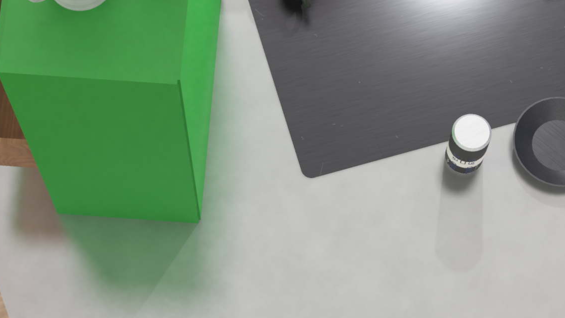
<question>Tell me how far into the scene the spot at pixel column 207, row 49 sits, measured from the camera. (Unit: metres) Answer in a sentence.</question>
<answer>In camera coordinates, the spot at pixel column 207, row 49 has a depth of 2.61m.</answer>
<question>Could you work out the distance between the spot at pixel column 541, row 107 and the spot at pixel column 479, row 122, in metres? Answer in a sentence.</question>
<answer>Between the spot at pixel column 541, row 107 and the spot at pixel column 479, row 122, the distance is 0.17m.</answer>
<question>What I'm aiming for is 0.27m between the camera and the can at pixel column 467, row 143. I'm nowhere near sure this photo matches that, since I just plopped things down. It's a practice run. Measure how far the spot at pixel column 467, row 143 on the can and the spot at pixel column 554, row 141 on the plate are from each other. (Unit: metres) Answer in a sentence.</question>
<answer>The vector from the spot at pixel column 467, row 143 on the can to the spot at pixel column 554, row 141 on the plate has a length of 0.21m.</answer>
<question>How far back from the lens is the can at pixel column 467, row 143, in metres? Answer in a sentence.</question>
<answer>In camera coordinates, the can at pixel column 467, row 143 has a depth of 2.64m.</answer>
